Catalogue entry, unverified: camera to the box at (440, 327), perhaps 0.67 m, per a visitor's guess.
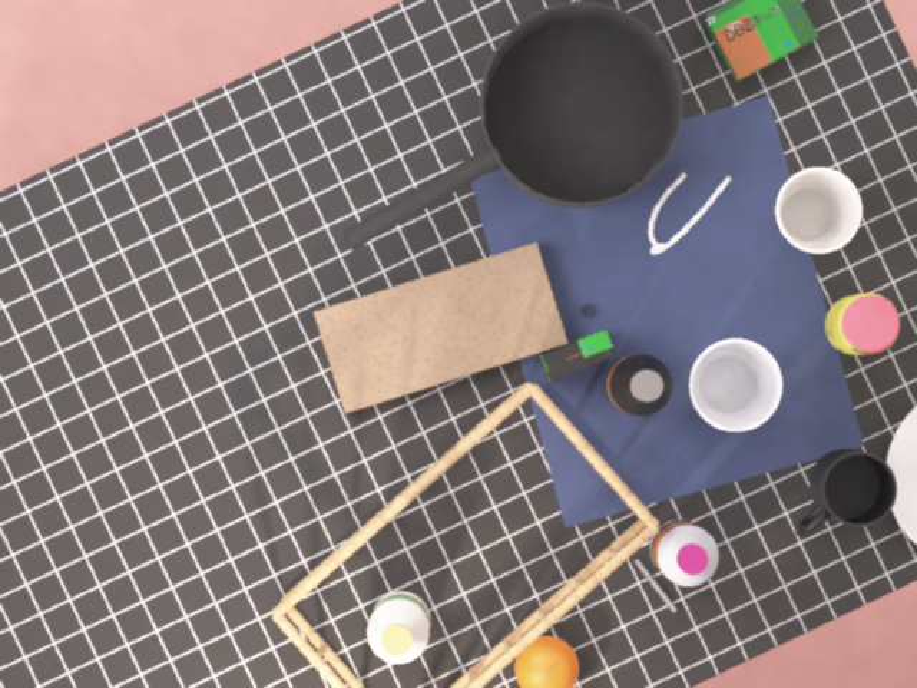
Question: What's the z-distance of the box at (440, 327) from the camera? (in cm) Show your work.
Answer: Real size ≈ 23.3 cm
Edges: (330, 362), (552, 293)
Apparent size = sqrt((552 - 330)^2 + (362 - 293)^2) = 232 px
Focal length ≈ 3180 px
Distance from the camera = focal length * real size / apparent size = 3180 * 23.3 / 232 = 319.4 cm
